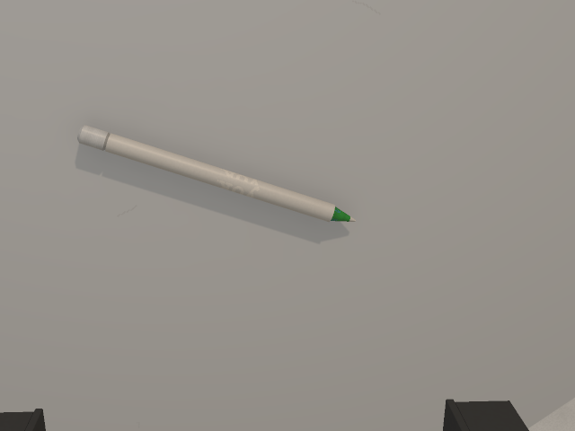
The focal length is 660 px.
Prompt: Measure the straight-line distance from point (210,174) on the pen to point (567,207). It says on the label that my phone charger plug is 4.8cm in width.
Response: 14.9cm

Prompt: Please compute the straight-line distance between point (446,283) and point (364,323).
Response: 4cm

